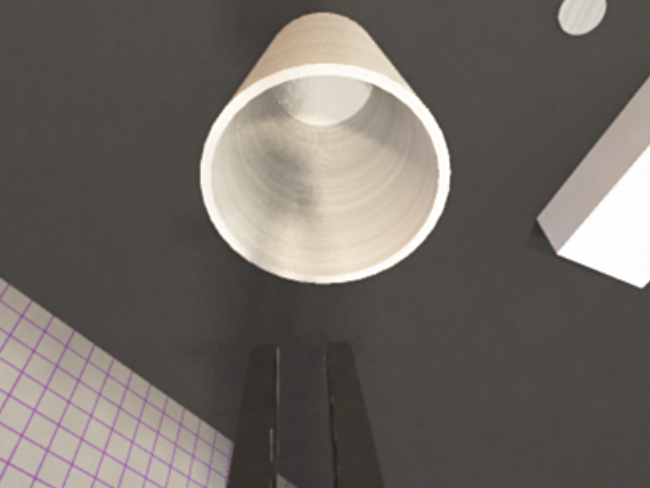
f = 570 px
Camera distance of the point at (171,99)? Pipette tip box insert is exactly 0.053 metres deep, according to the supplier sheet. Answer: 0.265 metres
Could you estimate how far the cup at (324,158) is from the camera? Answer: 0.248 metres
